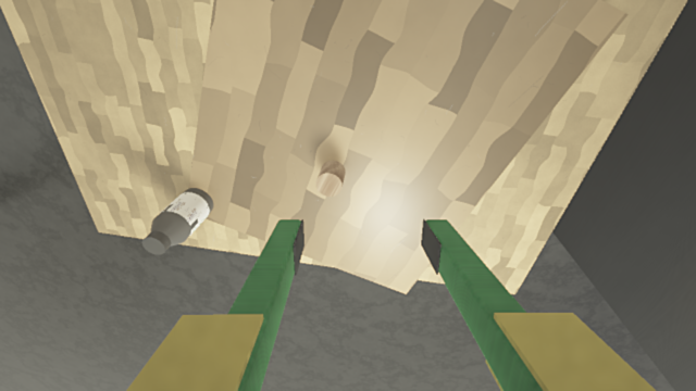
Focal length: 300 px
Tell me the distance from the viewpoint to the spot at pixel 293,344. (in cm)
178.9 cm

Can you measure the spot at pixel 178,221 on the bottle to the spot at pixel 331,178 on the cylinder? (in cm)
21.7 cm

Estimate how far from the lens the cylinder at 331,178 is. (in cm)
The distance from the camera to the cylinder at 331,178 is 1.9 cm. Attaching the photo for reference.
I think there's been a mix-up: it looks like 38.9 cm, not 1.9 cm.

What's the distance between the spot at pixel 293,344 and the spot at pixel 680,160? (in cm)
184 cm

